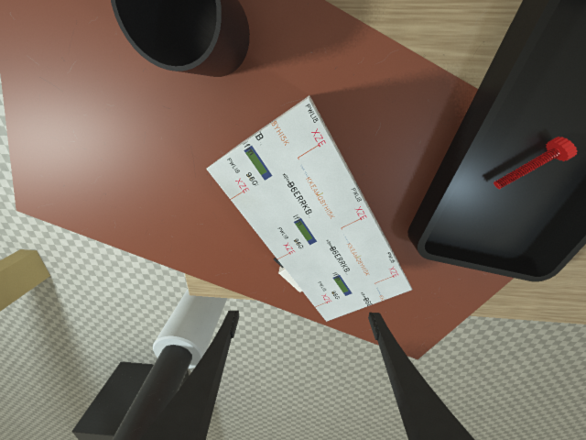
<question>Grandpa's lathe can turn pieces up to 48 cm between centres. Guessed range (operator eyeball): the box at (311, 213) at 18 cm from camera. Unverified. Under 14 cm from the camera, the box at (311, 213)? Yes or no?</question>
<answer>no</answer>
